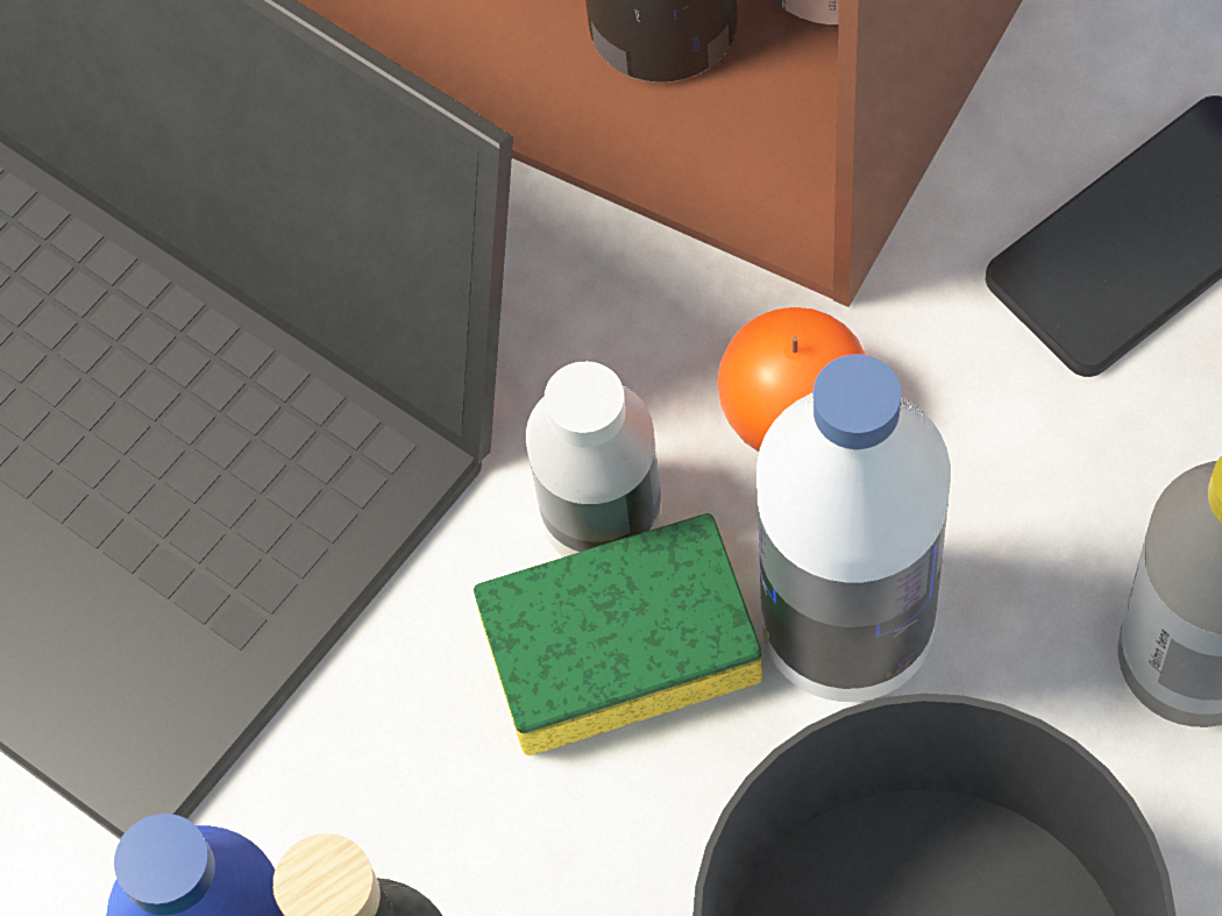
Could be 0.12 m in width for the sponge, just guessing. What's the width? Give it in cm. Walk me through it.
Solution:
Depth ≈ 111.4 cm
Endpoints: (593, 549), (647, 717)
Span in the image = √((647 − 593)² + (717 − 549)²) = 176 px
Focal length ≈ 2820 px
Physical span = depth × span in the image ÷ focal length = 111.4 × 176 ÷ 2820 = 7.0 cm
